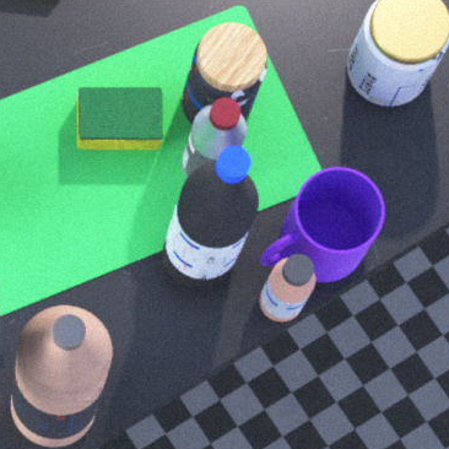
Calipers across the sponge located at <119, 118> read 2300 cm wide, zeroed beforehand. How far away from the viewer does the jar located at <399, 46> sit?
228 cm
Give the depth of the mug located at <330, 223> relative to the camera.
238 cm
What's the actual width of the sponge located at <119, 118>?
2300 cm can't be right. It looks like about 9 cm.
